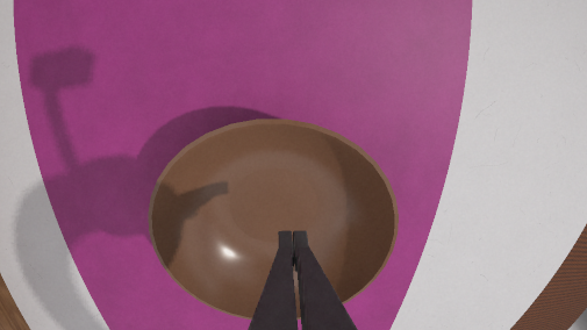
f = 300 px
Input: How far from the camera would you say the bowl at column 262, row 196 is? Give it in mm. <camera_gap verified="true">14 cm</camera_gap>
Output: 140 mm
